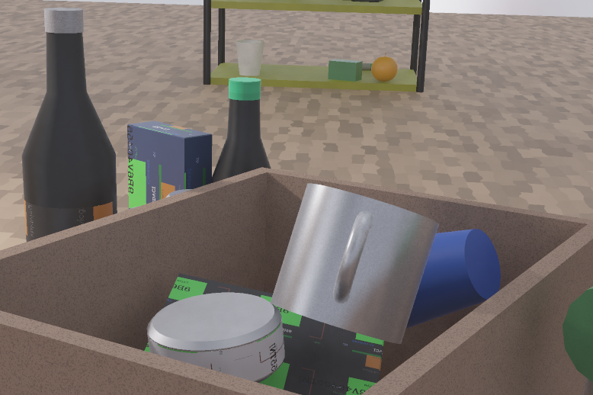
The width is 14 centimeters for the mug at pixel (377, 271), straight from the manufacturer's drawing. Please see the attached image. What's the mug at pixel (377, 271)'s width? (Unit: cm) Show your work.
True span ≈ 14.0 cm, as given
There's nothing to calculate: the width is 14.0 cm.
